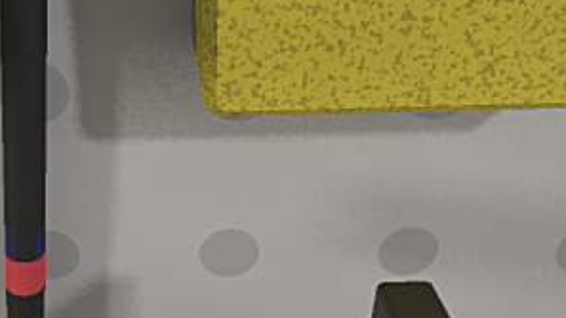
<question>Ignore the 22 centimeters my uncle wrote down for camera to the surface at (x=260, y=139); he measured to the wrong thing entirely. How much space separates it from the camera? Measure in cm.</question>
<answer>14 centimeters.</answer>
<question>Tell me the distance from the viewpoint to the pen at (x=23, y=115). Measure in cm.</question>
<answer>12 centimeters.</answer>
